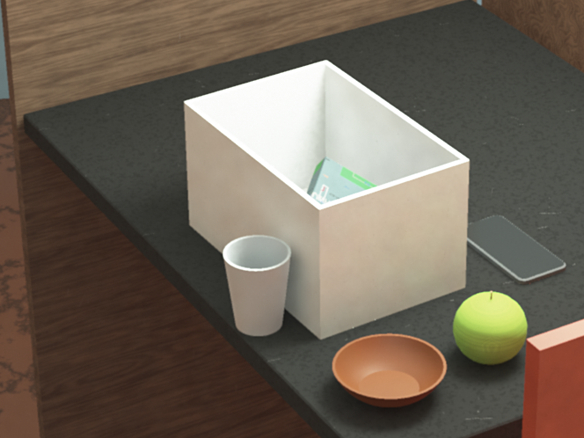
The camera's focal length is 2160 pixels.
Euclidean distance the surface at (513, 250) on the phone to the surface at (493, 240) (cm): 3
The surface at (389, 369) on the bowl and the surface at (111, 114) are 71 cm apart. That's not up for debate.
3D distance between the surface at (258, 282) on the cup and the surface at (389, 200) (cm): 17
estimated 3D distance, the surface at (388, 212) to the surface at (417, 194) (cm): 4
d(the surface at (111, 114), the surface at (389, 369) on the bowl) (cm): 71
